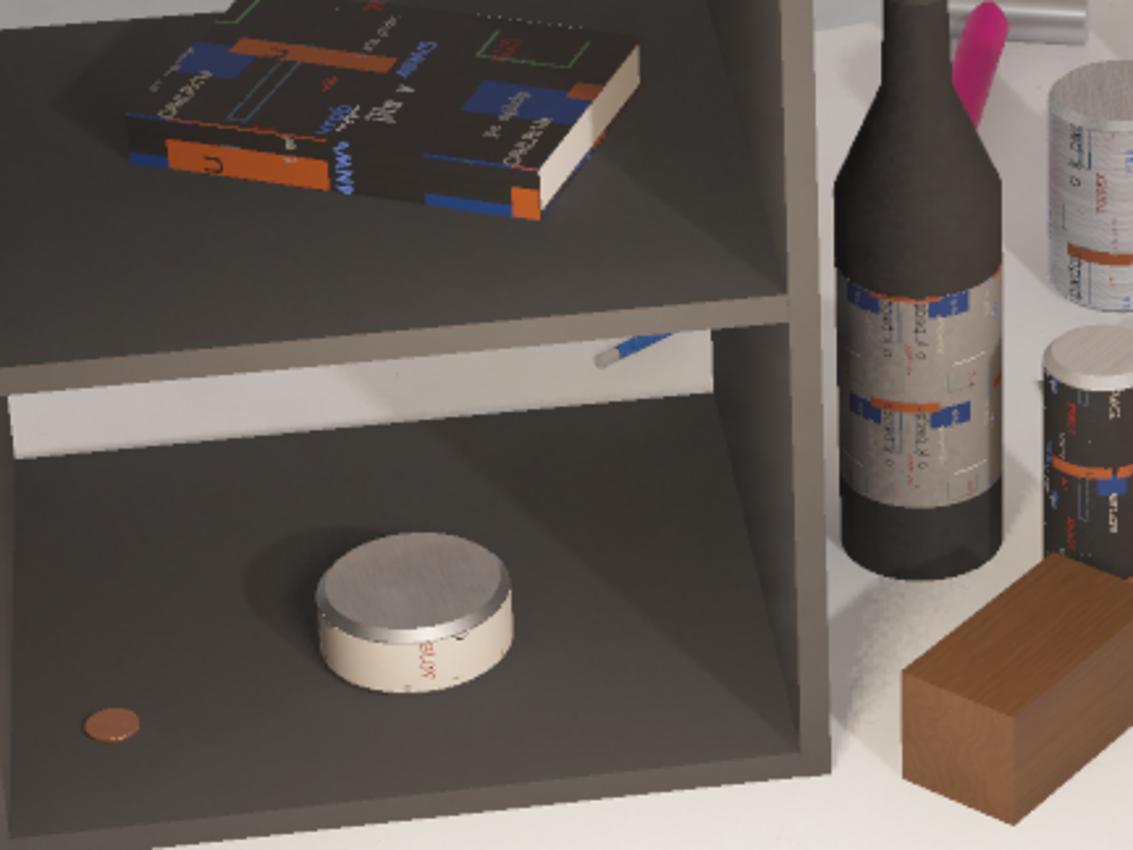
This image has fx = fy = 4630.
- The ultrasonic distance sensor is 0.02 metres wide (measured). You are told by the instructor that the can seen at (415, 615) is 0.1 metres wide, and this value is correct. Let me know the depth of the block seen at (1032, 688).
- That's 2.35 metres.
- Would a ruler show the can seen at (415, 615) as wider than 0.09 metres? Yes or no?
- yes
